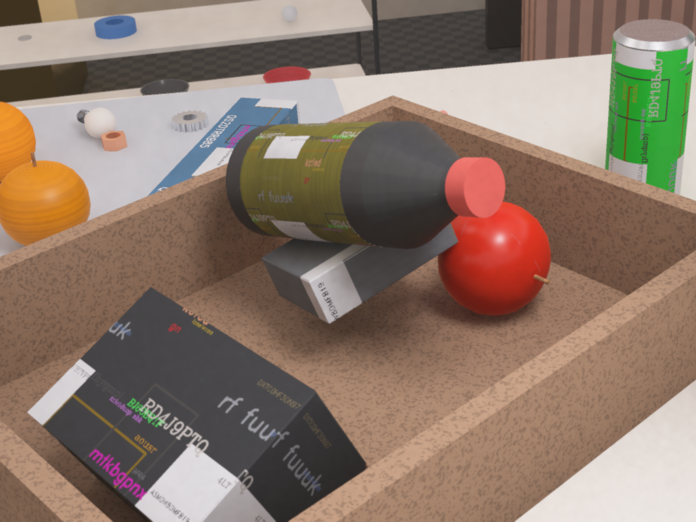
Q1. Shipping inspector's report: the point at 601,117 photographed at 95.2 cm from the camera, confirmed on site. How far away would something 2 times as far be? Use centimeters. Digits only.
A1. 190.4

